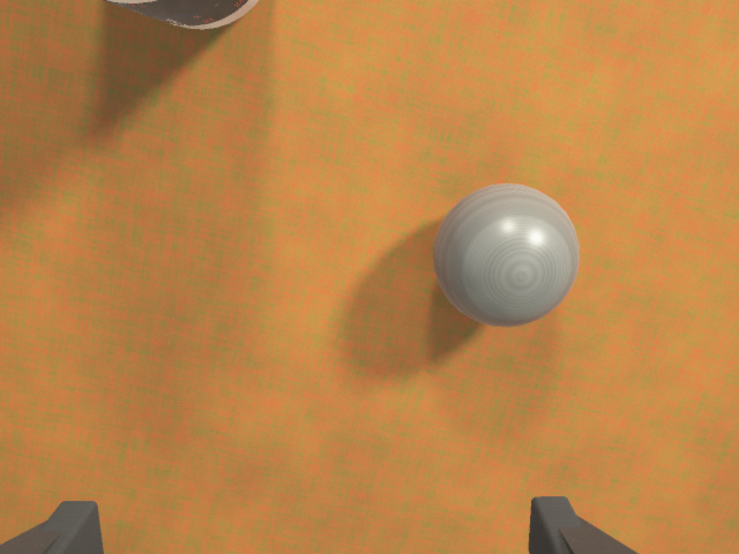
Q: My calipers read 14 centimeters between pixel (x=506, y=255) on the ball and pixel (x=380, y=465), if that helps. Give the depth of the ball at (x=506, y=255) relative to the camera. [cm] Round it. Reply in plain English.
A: Depth: 22 centimeters.
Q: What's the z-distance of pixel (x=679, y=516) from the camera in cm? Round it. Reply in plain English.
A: The camera is 32 centimeters from pixel (x=679, y=516).
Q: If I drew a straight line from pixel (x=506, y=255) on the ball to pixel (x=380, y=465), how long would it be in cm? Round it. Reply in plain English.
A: According to the information above, 14 centimeters.
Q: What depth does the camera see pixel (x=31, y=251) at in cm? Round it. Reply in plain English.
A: 28 centimeters from the camera.
